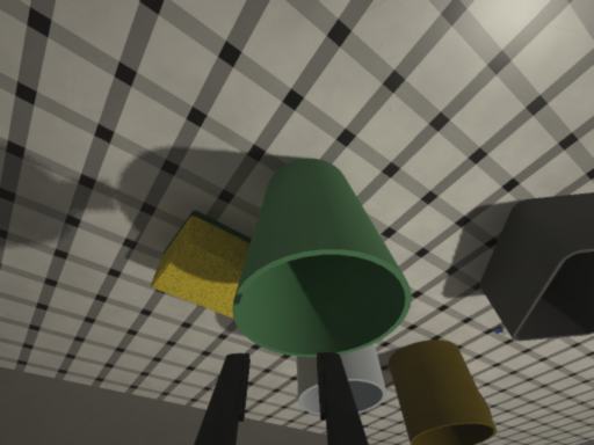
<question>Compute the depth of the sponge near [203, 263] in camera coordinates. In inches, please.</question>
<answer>8.9 inches</answer>
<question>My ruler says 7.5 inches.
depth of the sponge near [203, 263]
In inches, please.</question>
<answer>7.5 inches</answer>
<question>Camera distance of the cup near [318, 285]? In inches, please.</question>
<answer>7.2 inches</answer>
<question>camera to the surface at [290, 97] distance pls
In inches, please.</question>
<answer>6.4 inches</answer>
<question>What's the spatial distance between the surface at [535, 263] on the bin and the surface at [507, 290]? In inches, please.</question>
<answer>1.5 inches</answer>
